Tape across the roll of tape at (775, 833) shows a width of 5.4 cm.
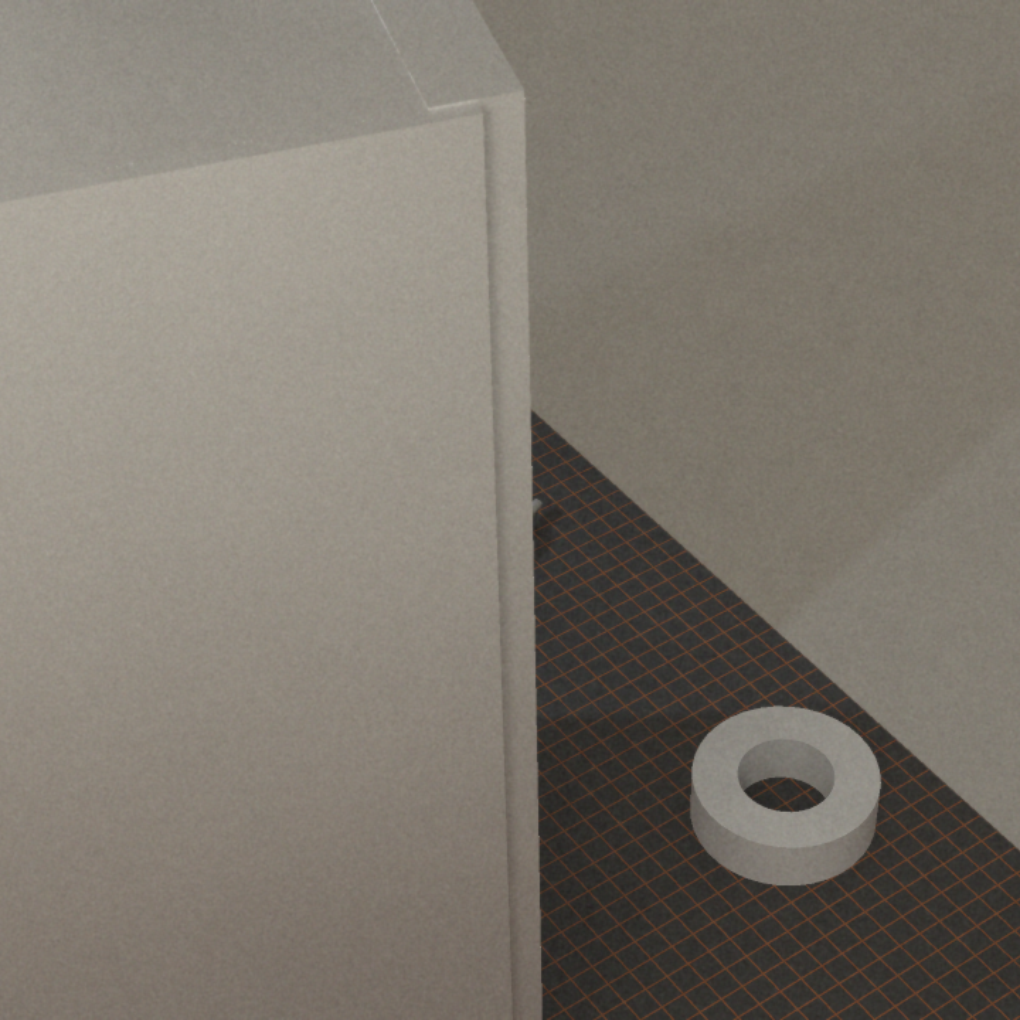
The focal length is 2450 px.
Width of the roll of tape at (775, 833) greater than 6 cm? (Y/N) N
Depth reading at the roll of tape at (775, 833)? around 70.6 cm
